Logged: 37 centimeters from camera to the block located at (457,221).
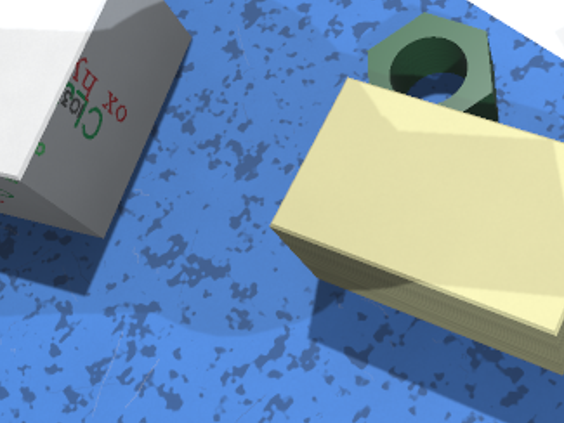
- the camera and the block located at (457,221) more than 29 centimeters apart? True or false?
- true
